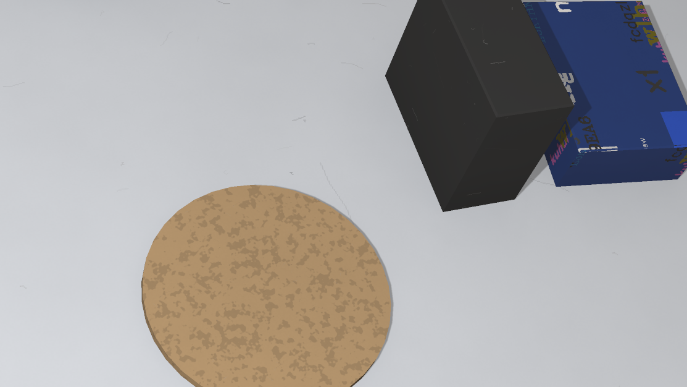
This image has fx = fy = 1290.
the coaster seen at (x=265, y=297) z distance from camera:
53.3 cm.
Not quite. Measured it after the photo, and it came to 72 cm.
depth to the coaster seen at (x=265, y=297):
72 cm.
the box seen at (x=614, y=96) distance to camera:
81.9 cm.
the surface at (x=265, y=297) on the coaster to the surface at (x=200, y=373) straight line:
6 cm.
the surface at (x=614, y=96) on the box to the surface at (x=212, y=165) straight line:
26 cm.
